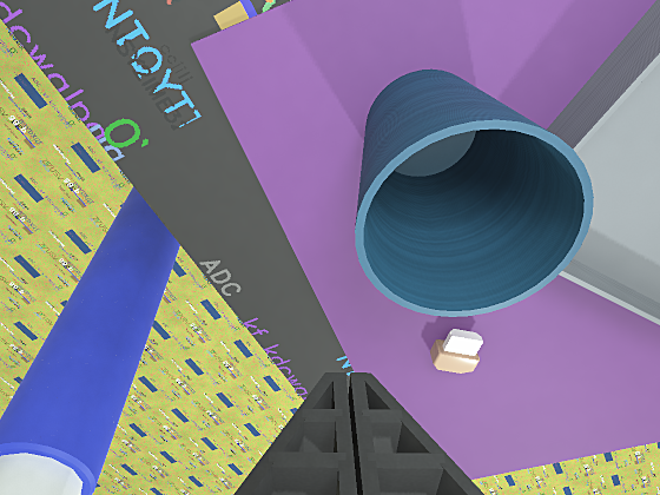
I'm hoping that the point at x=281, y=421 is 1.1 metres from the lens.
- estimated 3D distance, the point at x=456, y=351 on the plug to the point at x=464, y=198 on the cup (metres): 0.129
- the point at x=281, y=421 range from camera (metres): 1.776
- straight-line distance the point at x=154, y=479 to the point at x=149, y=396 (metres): 0.483
